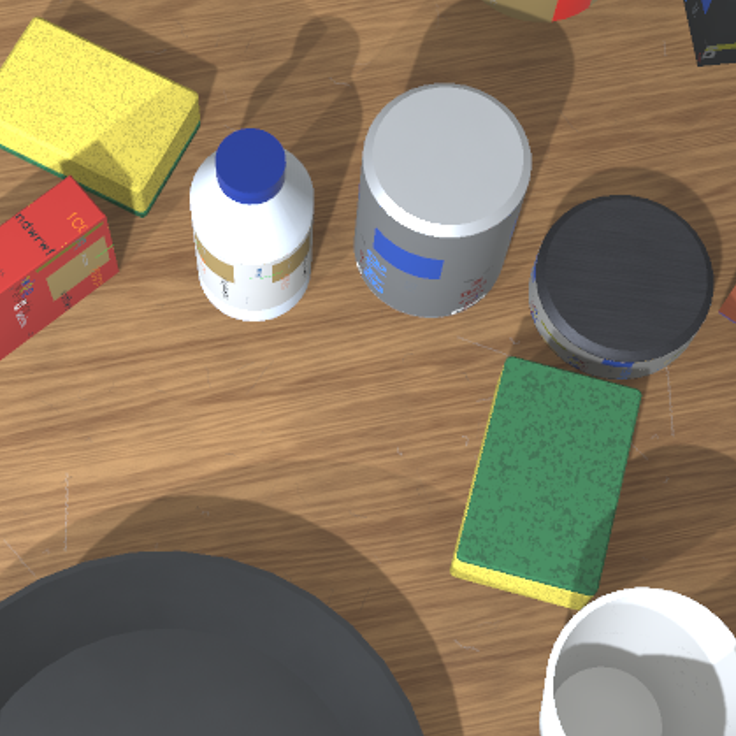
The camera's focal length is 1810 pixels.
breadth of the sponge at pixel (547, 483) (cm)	7
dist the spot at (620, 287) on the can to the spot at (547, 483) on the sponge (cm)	10
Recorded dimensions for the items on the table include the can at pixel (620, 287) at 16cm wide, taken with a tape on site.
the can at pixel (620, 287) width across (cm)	16
